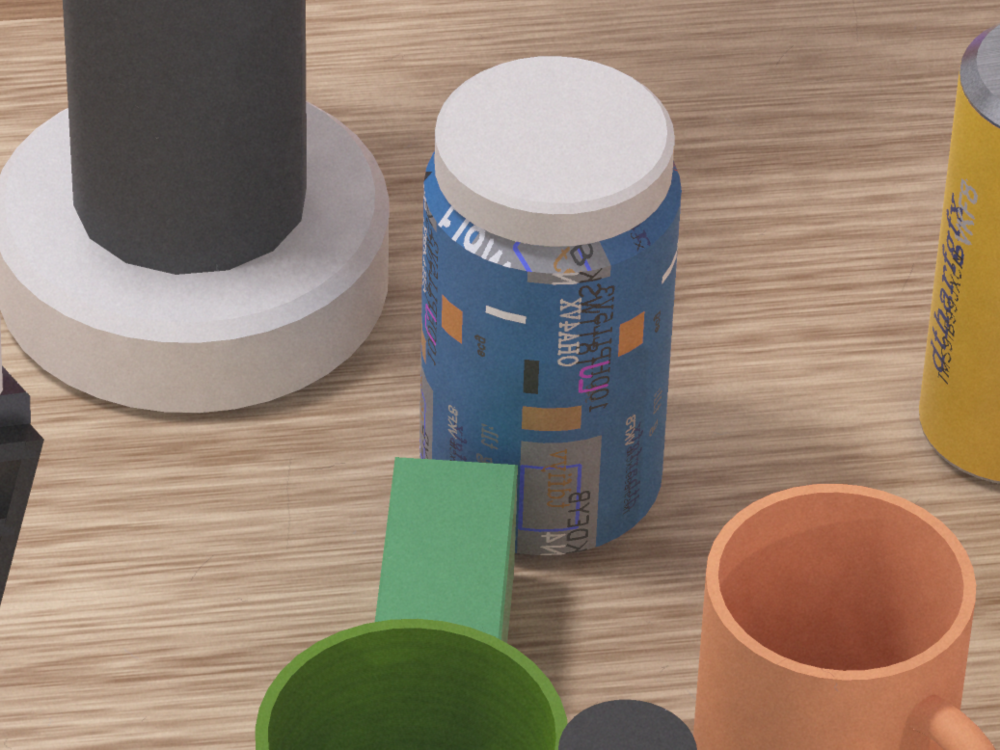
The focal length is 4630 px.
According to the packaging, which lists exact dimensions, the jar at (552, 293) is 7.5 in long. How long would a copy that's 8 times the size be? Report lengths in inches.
60
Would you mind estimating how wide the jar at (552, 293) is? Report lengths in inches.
3.6
